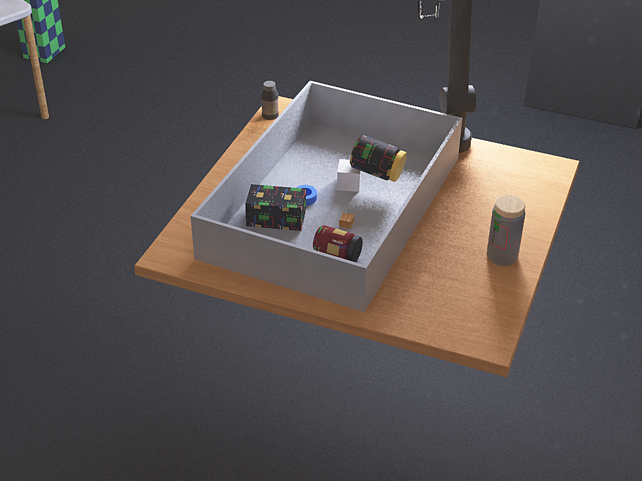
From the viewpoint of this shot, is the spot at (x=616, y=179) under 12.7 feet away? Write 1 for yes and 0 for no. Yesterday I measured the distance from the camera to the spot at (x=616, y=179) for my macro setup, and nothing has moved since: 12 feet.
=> 1
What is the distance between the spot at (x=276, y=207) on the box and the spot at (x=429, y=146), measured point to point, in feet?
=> It comes to 1.5 feet.
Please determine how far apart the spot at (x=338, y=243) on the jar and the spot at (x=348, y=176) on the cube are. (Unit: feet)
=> 0.8 feet
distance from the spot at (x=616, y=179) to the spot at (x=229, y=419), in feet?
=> Straight line: 5.4 feet.
